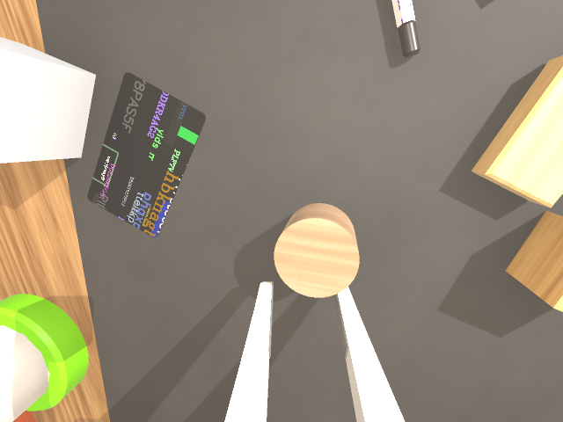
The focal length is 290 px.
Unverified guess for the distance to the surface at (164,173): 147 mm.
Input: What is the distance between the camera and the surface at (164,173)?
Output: 177 mm
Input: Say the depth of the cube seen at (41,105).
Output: 148 mm
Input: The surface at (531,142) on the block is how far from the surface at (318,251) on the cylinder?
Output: 103 mm
